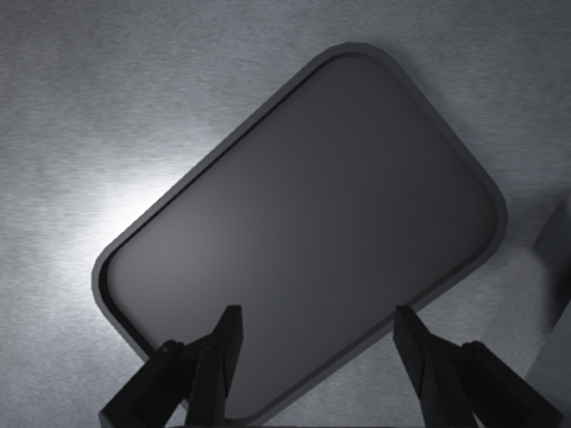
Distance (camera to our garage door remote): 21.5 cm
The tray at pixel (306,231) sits 24.2 cm from the camera.
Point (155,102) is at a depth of 25 cm.
